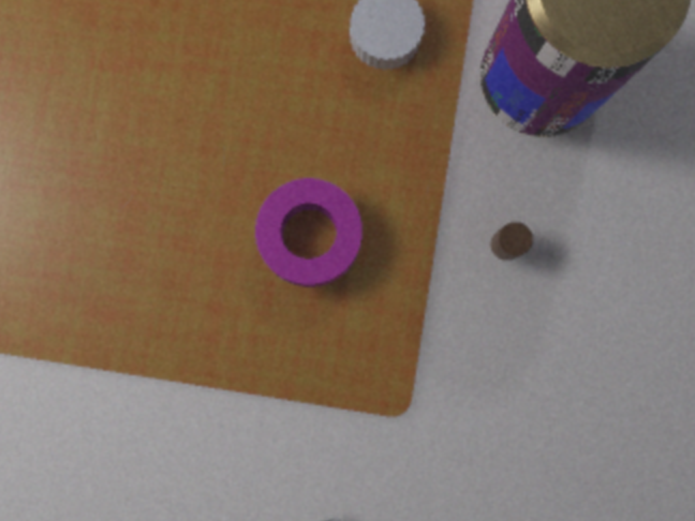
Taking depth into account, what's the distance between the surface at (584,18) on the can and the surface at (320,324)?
0.207 m
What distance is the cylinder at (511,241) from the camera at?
0.4 m
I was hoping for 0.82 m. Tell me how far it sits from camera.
0.4 m
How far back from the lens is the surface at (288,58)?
0.433 m
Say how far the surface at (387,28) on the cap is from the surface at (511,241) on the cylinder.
0.142 m
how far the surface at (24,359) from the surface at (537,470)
0.308 m
